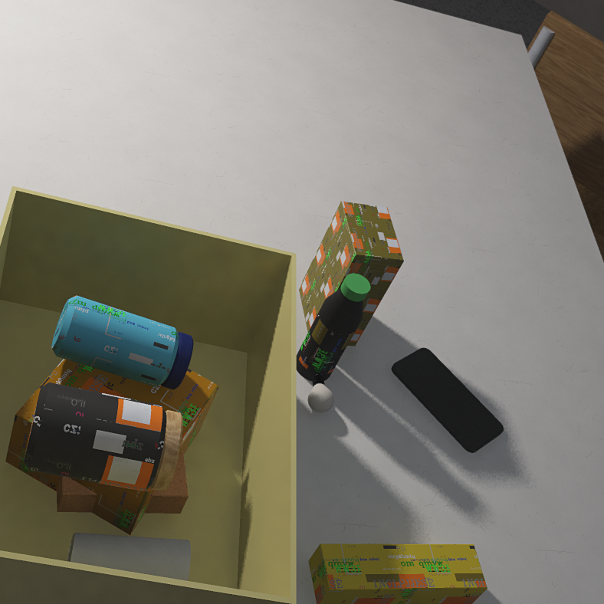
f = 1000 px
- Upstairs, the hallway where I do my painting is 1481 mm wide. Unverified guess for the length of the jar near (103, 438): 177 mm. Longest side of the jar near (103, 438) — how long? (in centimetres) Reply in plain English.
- The longest visible dimension of the jar near (103, 438) is 12.7 centimetres.
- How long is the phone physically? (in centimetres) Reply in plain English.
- The span of the phone along its longest direction is 14.4 centimetres.
